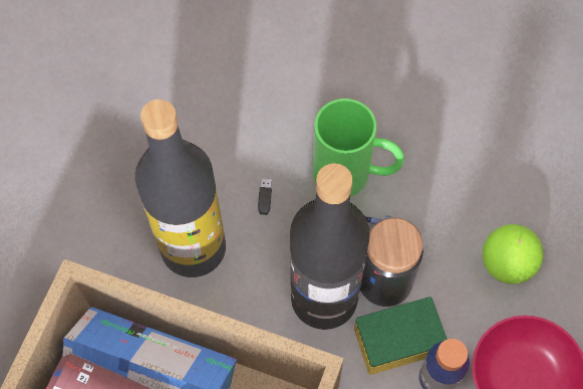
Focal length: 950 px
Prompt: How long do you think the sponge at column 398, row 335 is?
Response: about 92 millimeters

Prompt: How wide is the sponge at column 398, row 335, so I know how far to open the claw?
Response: about 62 millimeters

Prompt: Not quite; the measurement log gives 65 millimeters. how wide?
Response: 65 millimeters

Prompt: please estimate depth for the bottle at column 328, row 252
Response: about 924 millimeters

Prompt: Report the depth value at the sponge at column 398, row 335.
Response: about 1080 millimeters

